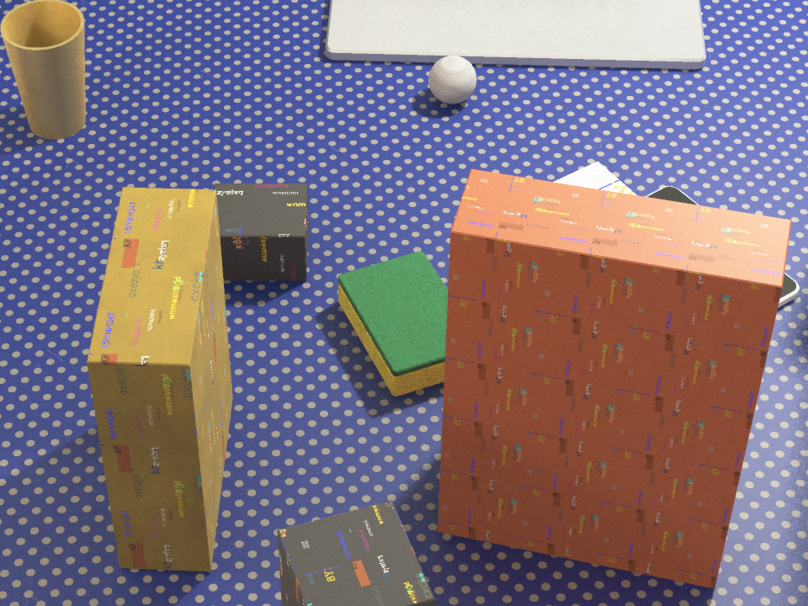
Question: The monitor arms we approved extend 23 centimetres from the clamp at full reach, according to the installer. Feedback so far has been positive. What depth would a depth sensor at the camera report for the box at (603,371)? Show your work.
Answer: Physical size ≈ 18.8 cm
Edges: (445, 355), (755, 404)
Size in pixels = √((755 - 445)² + (404 - 355)²) = 314 px
Focal length ≈ 1840 px
Depth = focal length · physical size / size in pixels = 1840 · 18.8 / 314 = 110.2 cm
